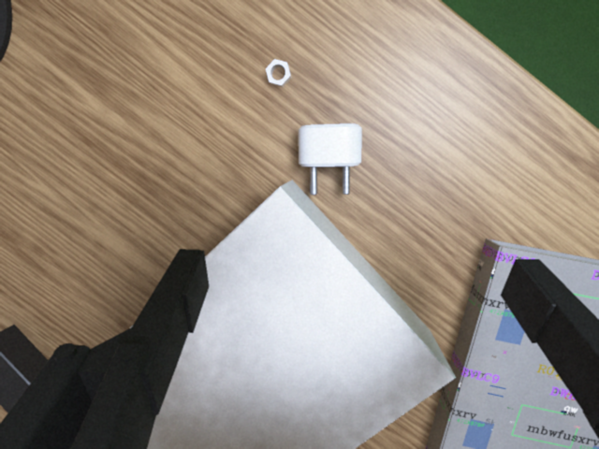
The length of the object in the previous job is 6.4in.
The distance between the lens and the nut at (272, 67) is 8.4in.
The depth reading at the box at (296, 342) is 7.5in.
